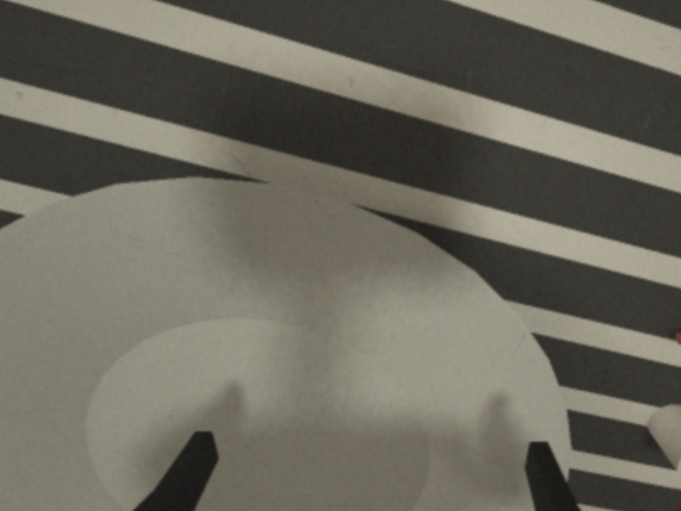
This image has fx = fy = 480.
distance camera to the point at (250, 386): 0.154 m
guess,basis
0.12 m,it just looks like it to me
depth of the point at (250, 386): 0.154 m
